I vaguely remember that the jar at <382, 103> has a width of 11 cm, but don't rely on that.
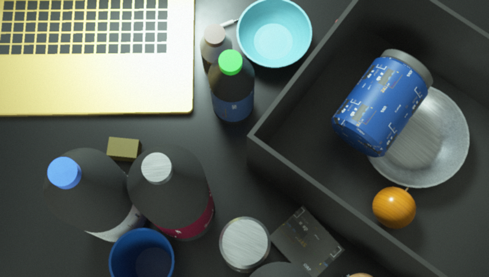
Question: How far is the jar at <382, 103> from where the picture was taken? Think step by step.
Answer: Physical size: about 8.6 cm
Edges: (357, 83), (408, 120)
Size in pixels = sqrt((408 - 357)^2 + (120 - 83)^2) = 63 px
Focal length: about 620 px
Distance = focal length * physical size / size in pixels = 620 * 8.6 / 63 = 84.6 cm
